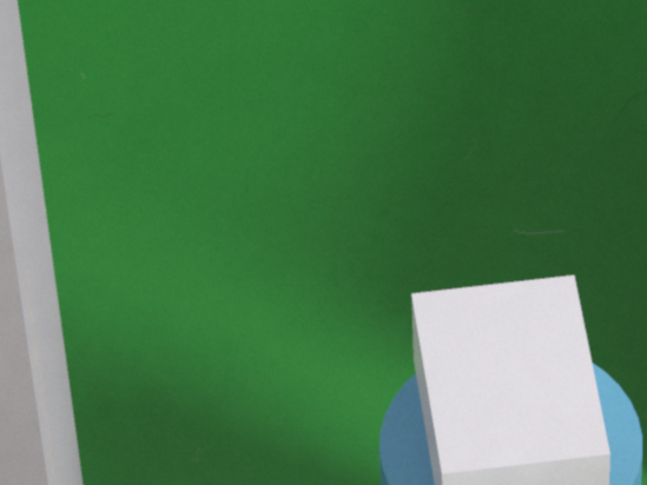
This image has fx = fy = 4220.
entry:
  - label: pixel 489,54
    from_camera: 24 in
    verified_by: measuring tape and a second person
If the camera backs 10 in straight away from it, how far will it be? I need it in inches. 34
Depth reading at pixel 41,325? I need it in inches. 17.9
